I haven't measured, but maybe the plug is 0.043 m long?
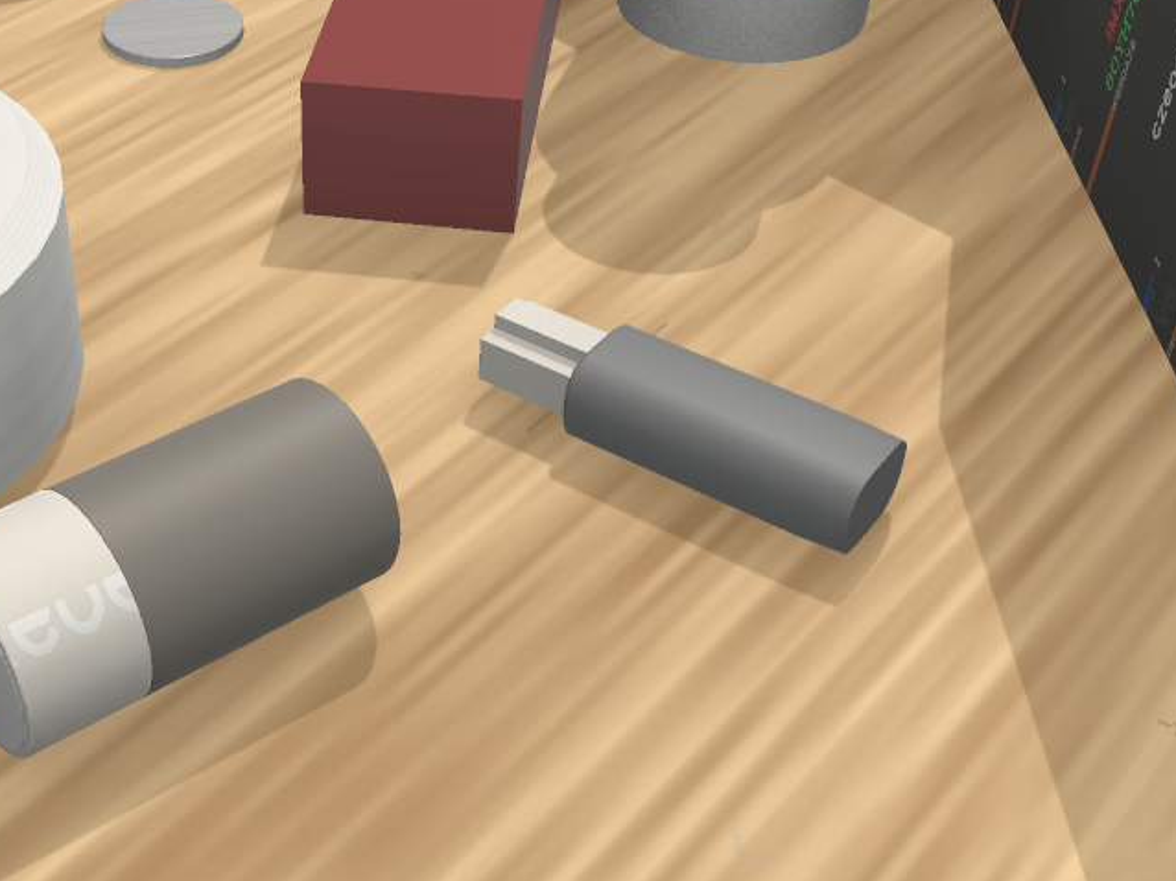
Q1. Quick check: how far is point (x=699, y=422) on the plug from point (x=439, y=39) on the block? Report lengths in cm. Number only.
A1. 8.7

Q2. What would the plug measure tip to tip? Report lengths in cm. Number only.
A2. 5.7

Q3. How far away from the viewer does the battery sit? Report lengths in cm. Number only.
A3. 19.9

